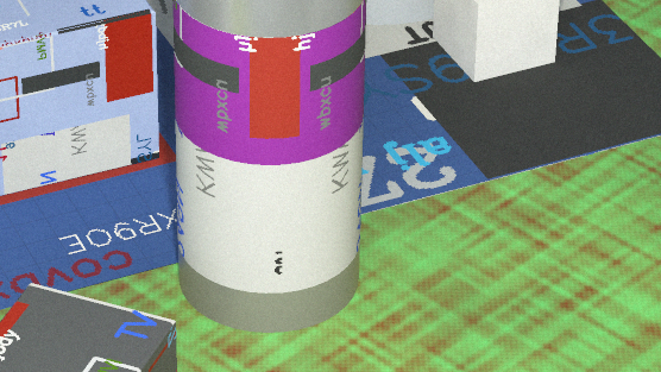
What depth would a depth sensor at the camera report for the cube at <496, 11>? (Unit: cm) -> Approx. 92.2 cm
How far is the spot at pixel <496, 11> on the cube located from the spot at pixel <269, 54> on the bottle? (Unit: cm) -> Approx. 17.4 cm
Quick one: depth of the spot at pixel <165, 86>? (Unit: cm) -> Approx. 93 cm
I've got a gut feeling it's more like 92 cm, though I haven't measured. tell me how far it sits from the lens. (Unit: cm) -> Approx. 93 cm
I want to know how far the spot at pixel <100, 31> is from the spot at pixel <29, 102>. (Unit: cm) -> Approx. 3.2 cm
